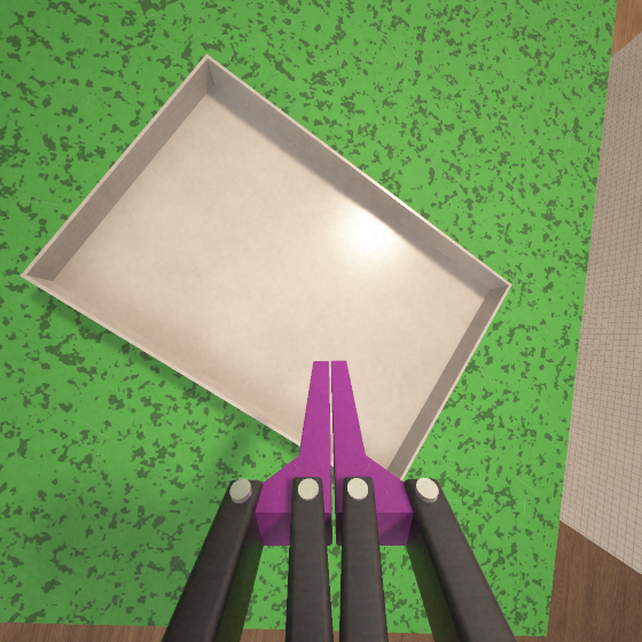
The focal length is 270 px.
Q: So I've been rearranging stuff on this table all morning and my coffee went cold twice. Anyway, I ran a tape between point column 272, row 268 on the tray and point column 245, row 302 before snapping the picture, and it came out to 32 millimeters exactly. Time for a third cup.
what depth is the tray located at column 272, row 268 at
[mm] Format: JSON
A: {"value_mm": 203}
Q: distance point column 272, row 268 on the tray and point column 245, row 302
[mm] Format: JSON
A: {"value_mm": 32}
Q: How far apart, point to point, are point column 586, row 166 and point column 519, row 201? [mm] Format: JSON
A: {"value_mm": 84}
